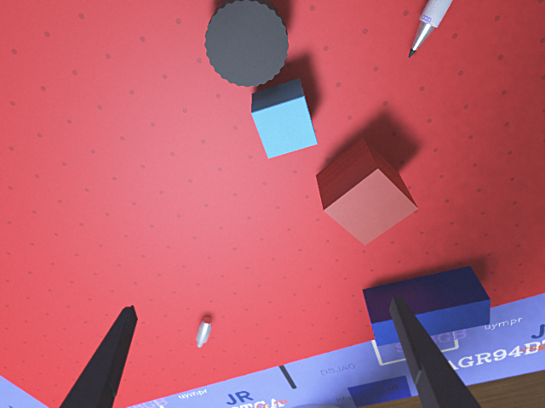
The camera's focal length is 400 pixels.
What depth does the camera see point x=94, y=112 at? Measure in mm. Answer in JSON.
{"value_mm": 239}
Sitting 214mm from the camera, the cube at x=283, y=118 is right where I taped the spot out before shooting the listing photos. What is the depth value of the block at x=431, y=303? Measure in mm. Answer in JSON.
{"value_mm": 305}
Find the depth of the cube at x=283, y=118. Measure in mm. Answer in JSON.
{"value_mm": 214}
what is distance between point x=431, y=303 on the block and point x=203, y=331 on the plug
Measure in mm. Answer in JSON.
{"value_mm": 185}
